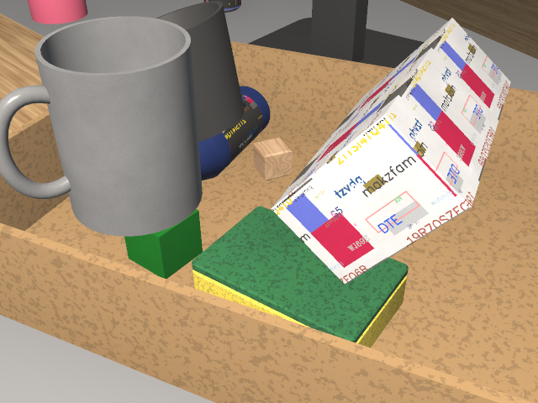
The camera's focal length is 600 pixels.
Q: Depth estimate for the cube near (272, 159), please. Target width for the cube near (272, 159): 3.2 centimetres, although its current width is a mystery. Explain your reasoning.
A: Actual span: about 3.3 cm
Endpoints: (254, 162), (292, 154)
Span in pixels = sqrt((292 - 254)^2 + (162 - 154)^2) = 39 px
Depth = focal length * actual span / span in pixels = 600 * 3.3 / 39 = 50.8 cm
